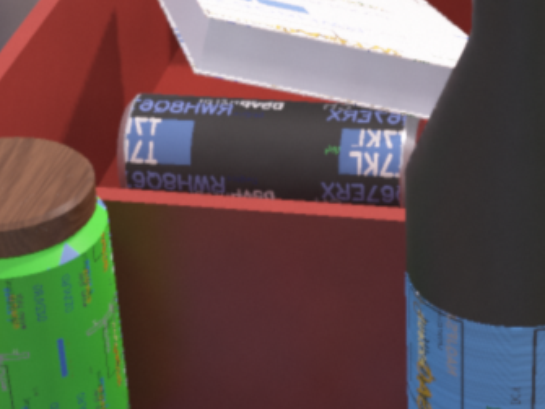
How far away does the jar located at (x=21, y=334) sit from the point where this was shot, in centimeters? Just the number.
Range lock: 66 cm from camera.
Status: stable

66

